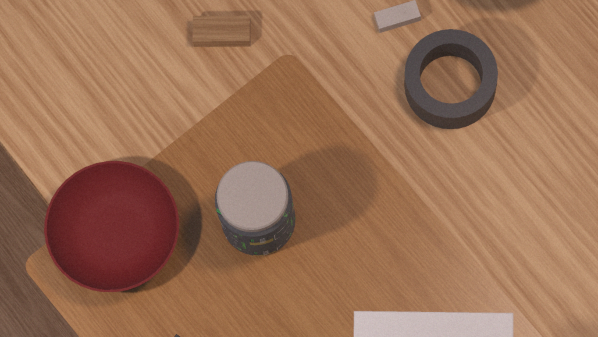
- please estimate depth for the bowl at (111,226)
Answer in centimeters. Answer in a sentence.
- The bowl at (111,226) is at a depth of 253cm.
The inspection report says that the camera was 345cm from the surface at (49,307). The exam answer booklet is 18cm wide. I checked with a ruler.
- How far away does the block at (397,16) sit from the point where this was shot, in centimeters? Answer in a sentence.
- Seen from the camera, the block at (397,16) lies at a depth of 257cm.
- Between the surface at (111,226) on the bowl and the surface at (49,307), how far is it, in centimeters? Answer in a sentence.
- In the real scene, the surface at (111,226) on the bowl and the surface at (49,307) are separated by 95cm, point to point.
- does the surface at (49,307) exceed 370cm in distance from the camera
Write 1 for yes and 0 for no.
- 0
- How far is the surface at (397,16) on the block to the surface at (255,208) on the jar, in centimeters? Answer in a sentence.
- A string stretched from the surface at (397,16) on the block to the surface at (255,208) on the jar would measure 33cm.
